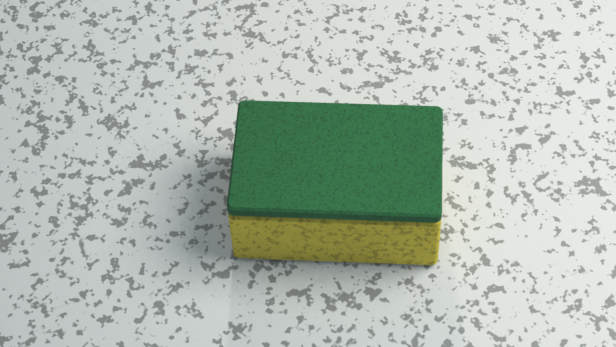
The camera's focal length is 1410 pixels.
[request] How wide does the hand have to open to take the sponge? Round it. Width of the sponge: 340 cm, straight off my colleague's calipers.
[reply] That 340 cm doesn't fit this picture. I'd estimate 9 cm.
